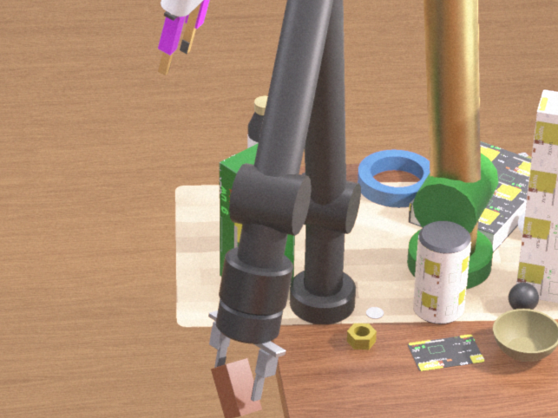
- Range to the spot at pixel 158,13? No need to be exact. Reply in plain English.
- Measured from the camera, the spot at pixel 158,13 is 454 centimeters away.
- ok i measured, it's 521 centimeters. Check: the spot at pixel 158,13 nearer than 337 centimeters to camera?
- Nope
